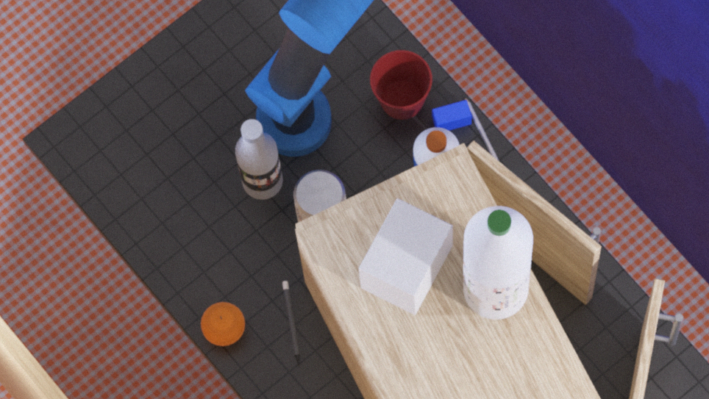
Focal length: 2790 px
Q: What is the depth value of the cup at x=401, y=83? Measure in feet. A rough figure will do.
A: 14 ft
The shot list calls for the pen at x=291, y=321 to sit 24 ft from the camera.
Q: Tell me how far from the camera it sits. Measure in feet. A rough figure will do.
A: 13 ft
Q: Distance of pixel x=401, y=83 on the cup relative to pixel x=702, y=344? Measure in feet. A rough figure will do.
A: 3 ft
